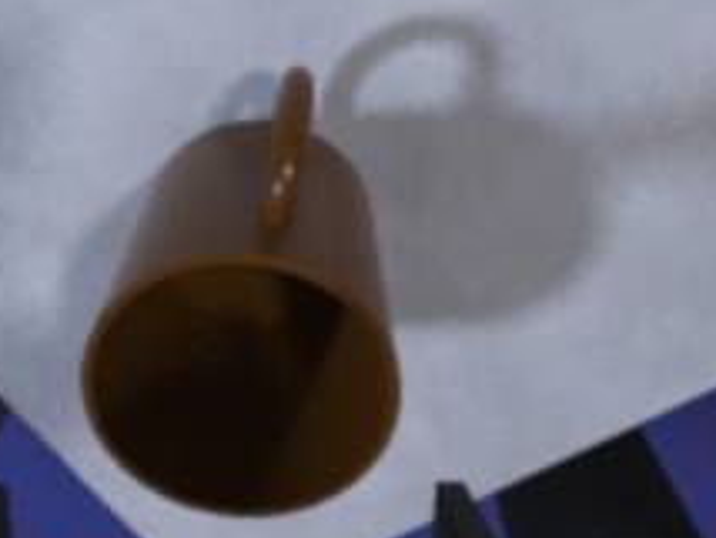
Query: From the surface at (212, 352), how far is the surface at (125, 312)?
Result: 54 mm
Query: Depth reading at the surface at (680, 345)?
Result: It's roughly 375 mm from the lens.
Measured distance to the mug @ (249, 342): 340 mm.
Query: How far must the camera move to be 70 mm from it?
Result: It works out to 270 mm.
